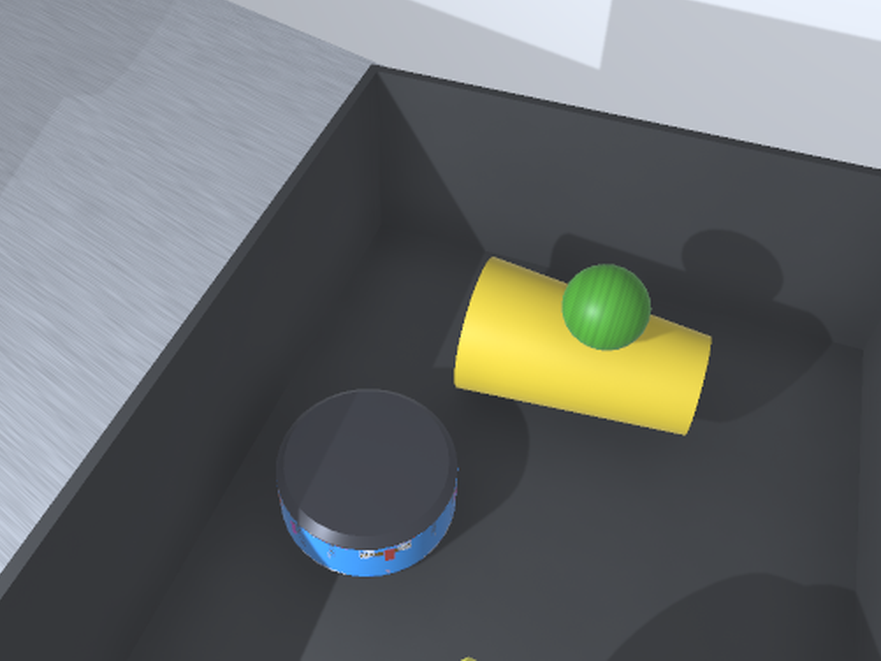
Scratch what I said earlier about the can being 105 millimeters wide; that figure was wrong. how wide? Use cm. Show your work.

Depth ≈ 40.7 cm
Edge pixels: (276, 482), (456, 482)
Apparent span = 456 − 276 = 180 px
Focal length ≈ 890 px
True span = depth × apparent span / focal length = 40.7 × 180 / 890 = 8.2 cm
